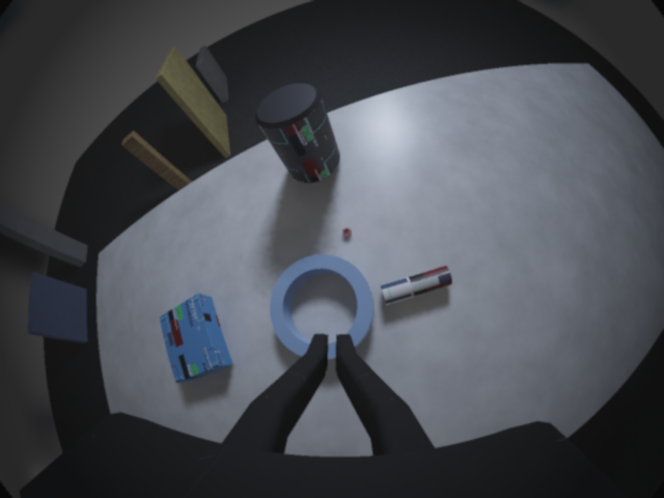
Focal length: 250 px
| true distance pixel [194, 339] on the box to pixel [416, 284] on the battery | 25.3 cm |
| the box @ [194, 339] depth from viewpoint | 25.2 cm |
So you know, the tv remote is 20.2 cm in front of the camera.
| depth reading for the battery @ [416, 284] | 22.8 cm |
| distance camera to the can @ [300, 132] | 23 cm |
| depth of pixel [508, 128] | 28.2 cm |
